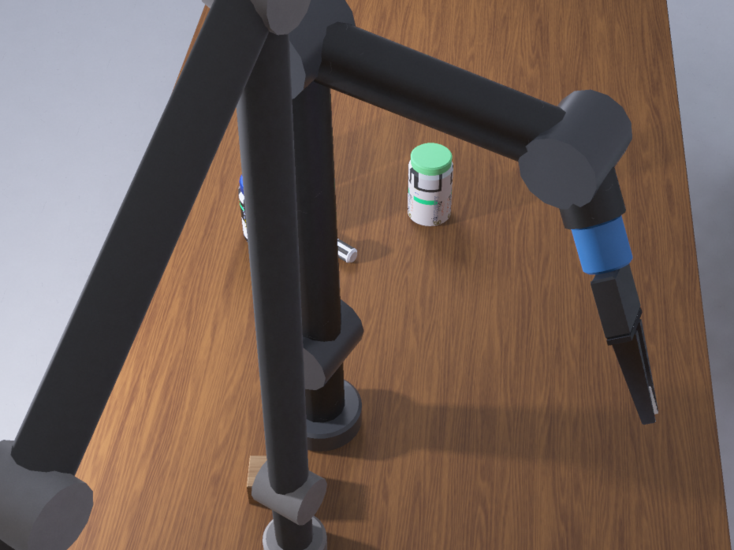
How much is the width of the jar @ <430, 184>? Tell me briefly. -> The width across the jar @ <430, 184> works out to 0.2 feet.
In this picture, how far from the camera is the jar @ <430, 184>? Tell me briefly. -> The z-distance from the camera to the jar @ <430, 184> is 5.5 feet.
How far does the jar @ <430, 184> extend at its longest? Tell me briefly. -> The span of the jar @ <430, 184> along its longest direction is 0.4 feet.
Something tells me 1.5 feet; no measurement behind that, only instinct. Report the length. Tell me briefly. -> The span of the jar @ <430, 184> along its longest direction is 0.4 feet.
